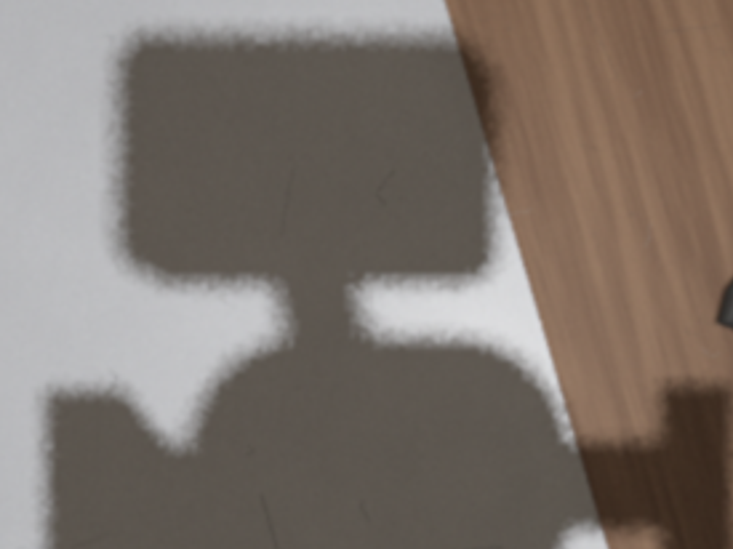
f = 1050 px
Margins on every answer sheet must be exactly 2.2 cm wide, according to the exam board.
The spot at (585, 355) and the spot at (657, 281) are 2.6 cm apart.
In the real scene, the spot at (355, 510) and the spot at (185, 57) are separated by 12 cm, point to point.
